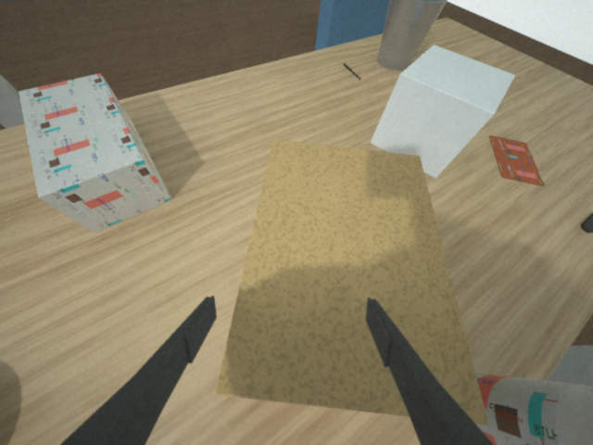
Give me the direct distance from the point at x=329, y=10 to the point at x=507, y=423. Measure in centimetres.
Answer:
199.8 centimetres
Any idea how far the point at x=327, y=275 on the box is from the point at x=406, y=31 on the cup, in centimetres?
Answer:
43.9 centimetres
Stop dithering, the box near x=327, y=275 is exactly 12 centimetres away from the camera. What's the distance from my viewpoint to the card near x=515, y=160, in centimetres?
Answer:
29.7 centimetres
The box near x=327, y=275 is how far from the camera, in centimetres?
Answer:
12 centimetres
